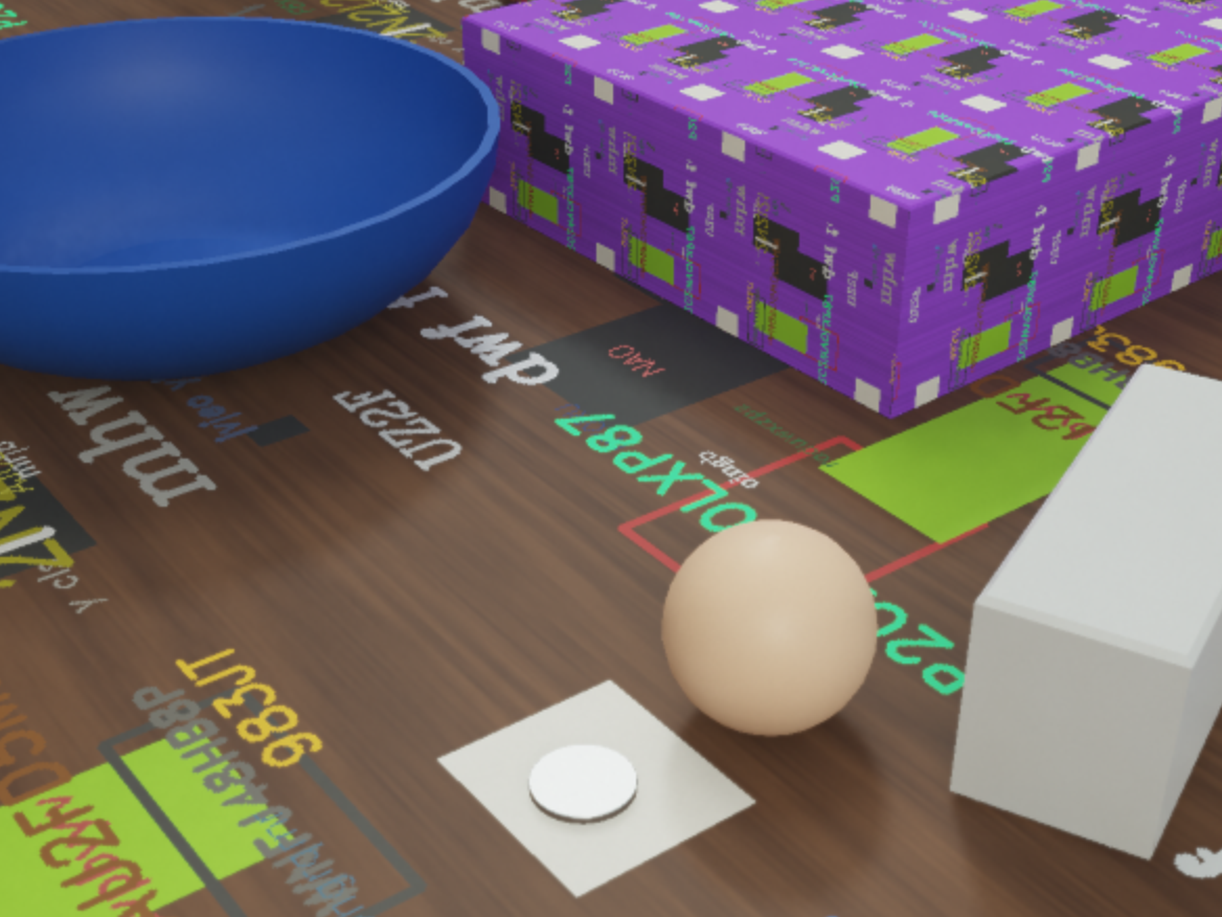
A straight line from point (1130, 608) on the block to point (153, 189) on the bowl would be 340mm long.
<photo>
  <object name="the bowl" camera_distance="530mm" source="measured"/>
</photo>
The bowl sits 530mm from the camera.
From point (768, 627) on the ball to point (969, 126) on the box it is 191mm.
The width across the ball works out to 38mm.
